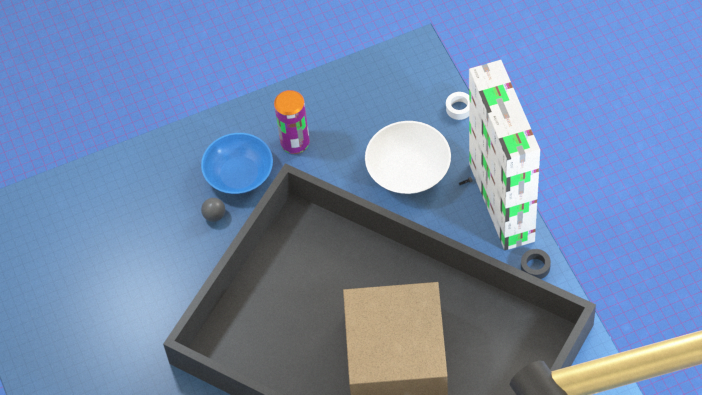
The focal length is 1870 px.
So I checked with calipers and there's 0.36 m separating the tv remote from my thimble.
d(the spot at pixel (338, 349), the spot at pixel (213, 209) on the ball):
0.34 m
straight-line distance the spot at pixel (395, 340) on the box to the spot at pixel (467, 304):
0.19 m
